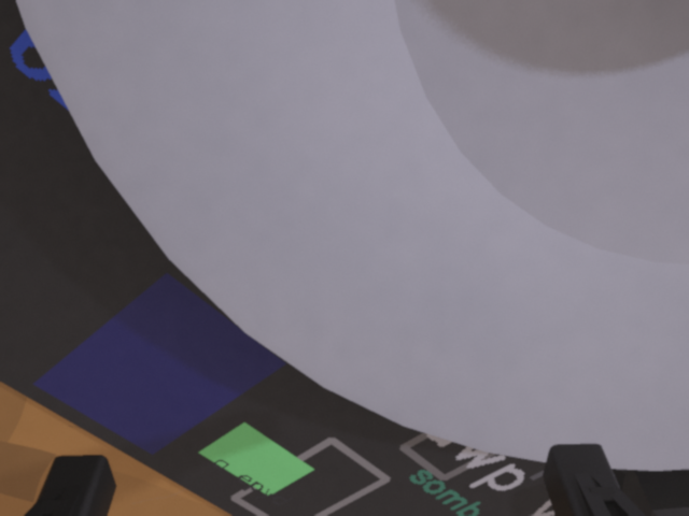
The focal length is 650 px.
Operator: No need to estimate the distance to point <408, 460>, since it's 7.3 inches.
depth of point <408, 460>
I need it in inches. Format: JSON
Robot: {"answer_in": 7.3}
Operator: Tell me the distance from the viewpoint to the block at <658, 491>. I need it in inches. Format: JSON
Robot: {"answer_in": 6.9}
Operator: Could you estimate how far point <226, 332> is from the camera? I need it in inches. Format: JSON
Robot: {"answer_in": 6.1}
